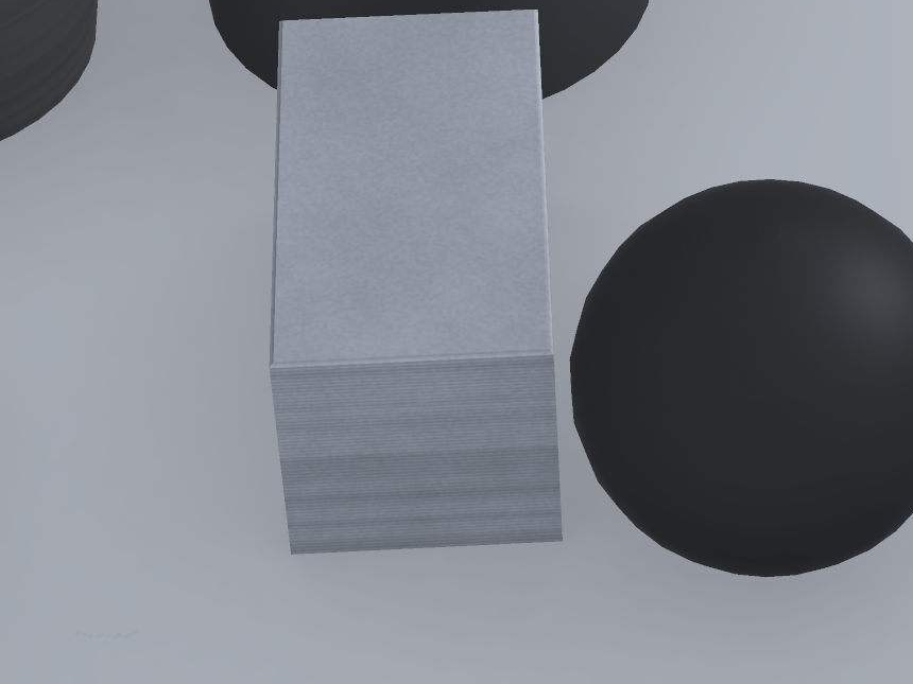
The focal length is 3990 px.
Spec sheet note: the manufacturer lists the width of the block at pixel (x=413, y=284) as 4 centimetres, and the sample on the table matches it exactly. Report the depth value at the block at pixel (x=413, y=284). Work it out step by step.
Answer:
Actual size = 4.0 cm (as stated)
Edges: (272, 288), (549, 275)
Size in the image = √((549 − 272)² + (288 − 275)²) = 277 px
Distance from the camera = focal length × actual size / size in the image = 3990 × 4.0 / 277 = 57.6 cm
